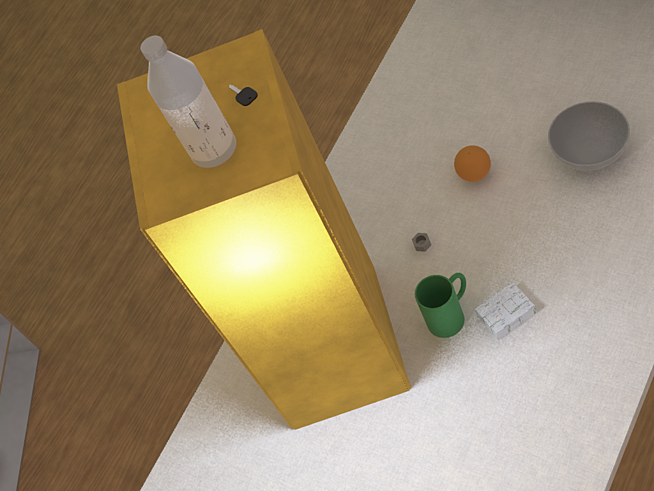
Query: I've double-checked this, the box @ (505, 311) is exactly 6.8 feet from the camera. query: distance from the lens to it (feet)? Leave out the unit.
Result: 6.8
